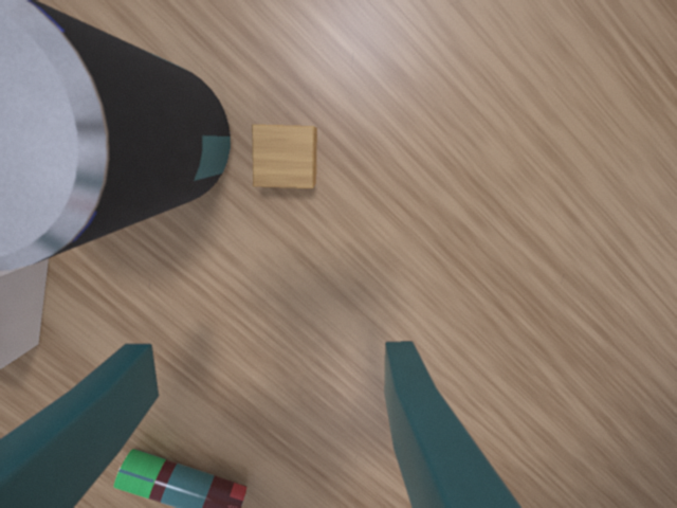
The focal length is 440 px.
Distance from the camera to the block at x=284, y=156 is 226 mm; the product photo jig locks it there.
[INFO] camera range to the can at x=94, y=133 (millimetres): 116
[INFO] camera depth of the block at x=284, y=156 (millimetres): 226
